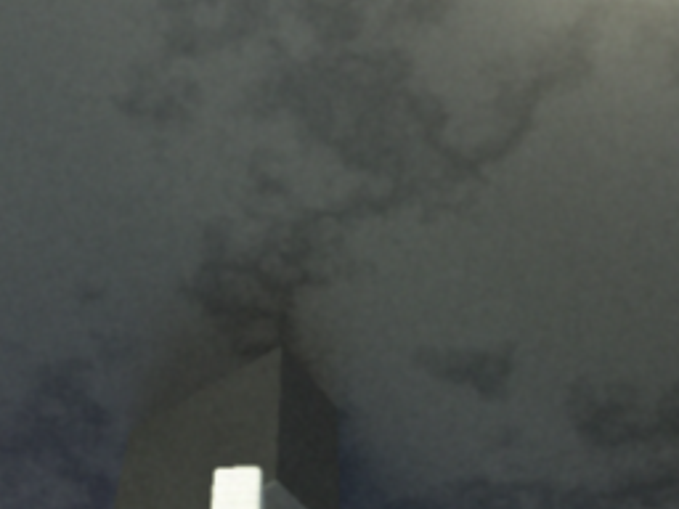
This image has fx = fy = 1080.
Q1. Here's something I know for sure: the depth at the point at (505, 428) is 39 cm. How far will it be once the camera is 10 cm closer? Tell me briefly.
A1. Going by the figure you gave, it's 29 cm.

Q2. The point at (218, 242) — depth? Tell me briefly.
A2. The depth at the point at (218, 242) is 34.3 cm.

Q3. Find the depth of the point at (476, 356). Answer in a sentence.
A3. The distance from the camera to the point at (476, 356) is 37.1 cm.

